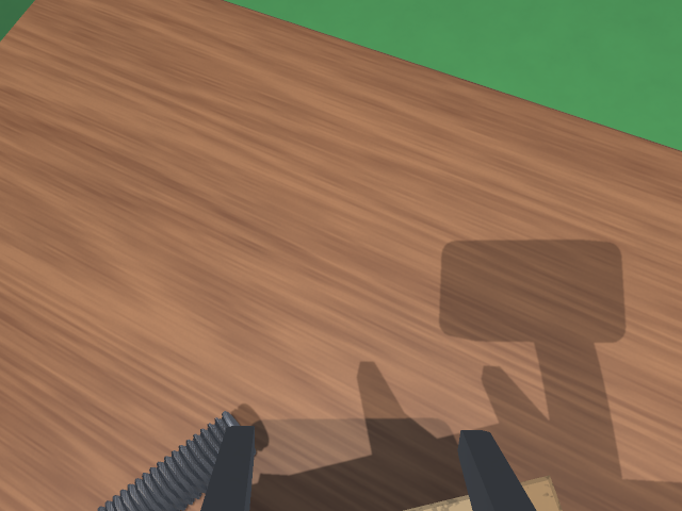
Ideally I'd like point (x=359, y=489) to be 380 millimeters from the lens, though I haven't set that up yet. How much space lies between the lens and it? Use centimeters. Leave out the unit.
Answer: 19.3
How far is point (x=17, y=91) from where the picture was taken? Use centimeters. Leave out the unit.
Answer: 27
